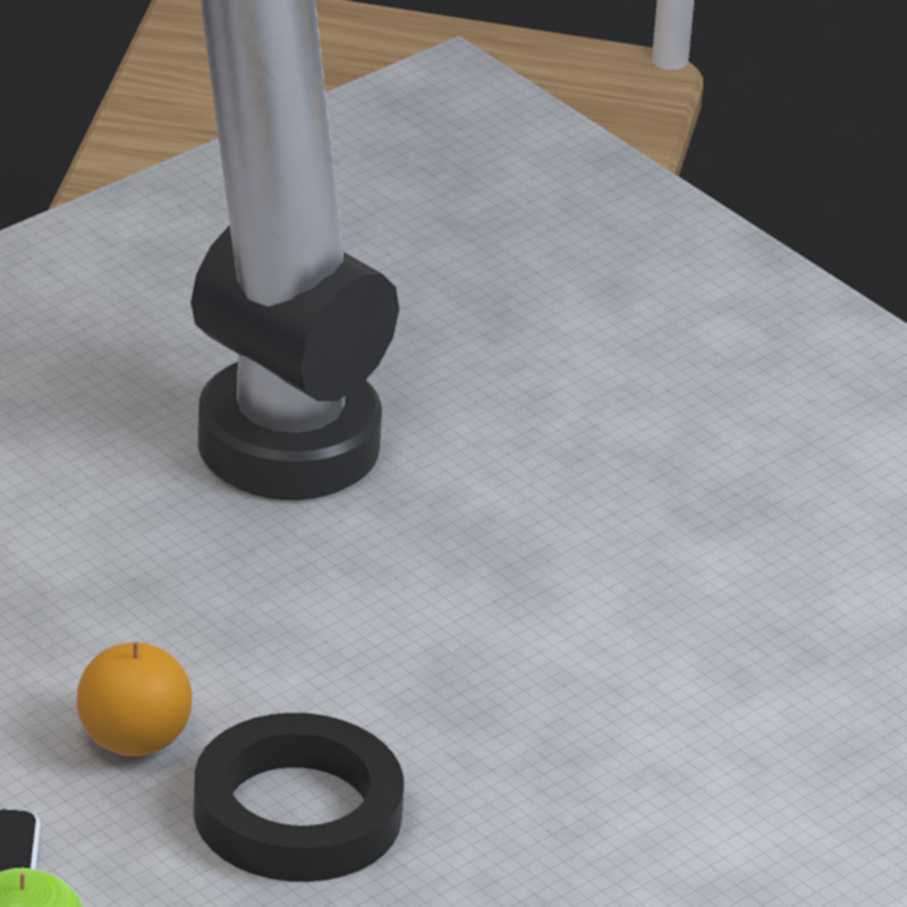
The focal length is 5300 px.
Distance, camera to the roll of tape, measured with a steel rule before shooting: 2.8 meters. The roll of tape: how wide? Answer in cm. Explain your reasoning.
Depth ≈ 280.0 cm, as given
Edge pixels: (193, 794), (403, 800)
Apparent size = √((403 − 193)² + (800 − 794)²) = 210 px
Physical size = depth × apparent size ÷ focal length = 280.0 × 210 ÷ 5300 = 11.1 cm
